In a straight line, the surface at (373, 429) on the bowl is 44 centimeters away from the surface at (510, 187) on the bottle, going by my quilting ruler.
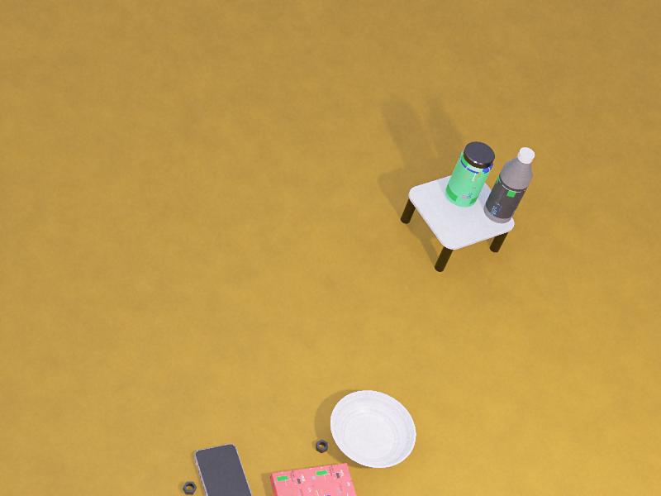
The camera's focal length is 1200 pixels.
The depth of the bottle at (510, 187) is 186 centimeters.
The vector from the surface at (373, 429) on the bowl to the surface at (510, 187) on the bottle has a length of 44 centimeters.
